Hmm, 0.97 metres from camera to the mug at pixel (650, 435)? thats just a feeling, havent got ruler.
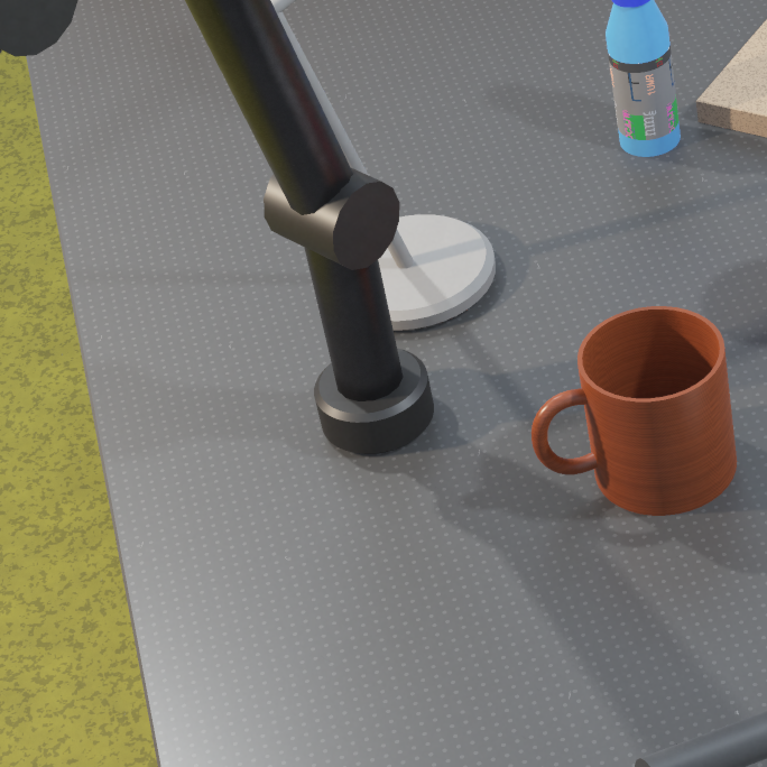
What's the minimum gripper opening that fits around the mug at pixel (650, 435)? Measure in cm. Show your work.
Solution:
Depth ~ 152.5 cm
Opposite edges: (577, 366), (735, 451)
Size in pixels = sqrt((735 - 577)**2 + (451 - 366)**2) = 179 px
Focal length ~ 2510 px
Real size = depth * size in pixels / focal length = 152.5 * 179 / 2510 = 10.9 cm
